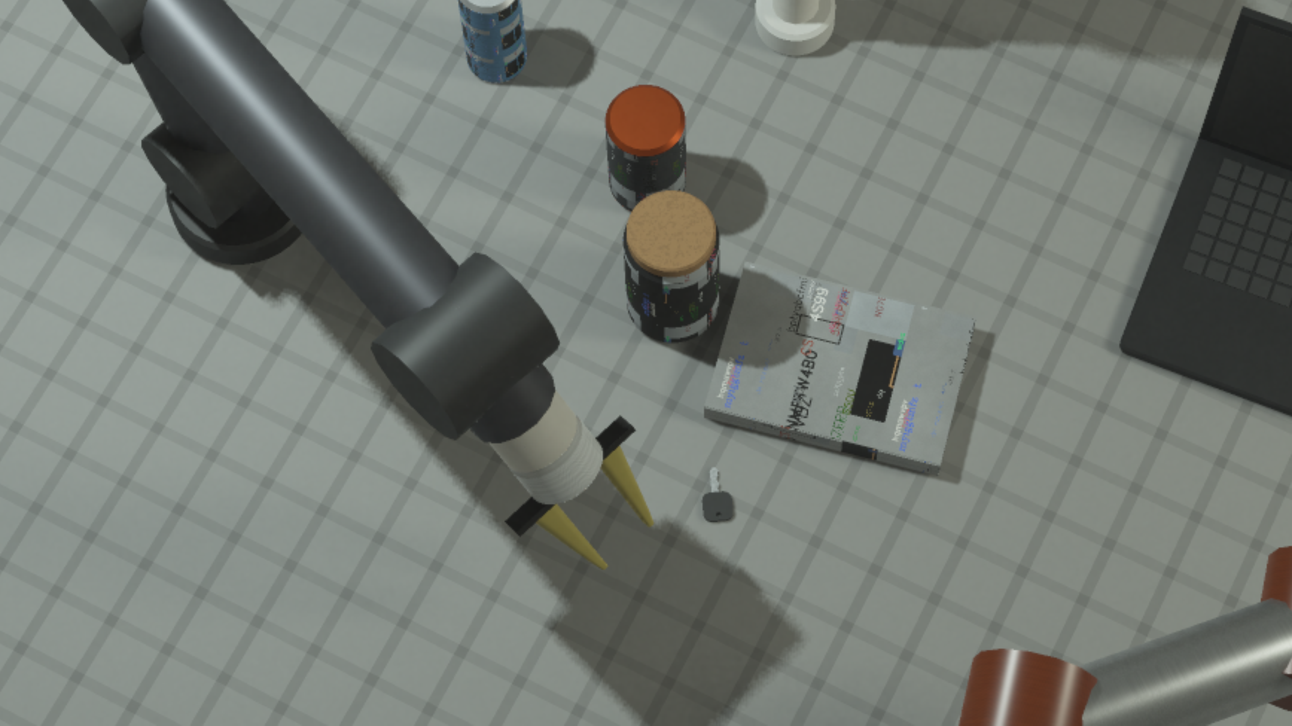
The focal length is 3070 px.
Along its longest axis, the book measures 0.2 m.
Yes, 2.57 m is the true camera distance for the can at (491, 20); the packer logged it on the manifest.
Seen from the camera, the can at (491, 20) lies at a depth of 2.57 m.
